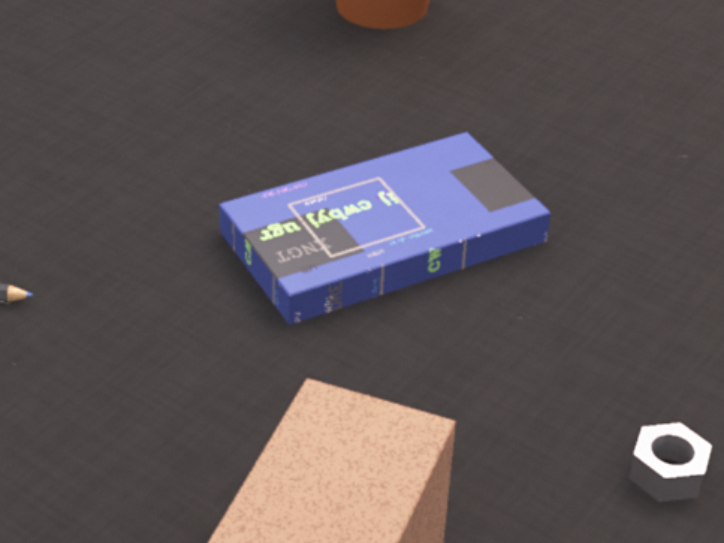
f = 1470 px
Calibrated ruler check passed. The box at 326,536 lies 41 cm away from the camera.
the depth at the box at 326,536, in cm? 41 cm
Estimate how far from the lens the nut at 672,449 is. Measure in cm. ~51.5 cm
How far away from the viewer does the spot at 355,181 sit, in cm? ~61.5 cm
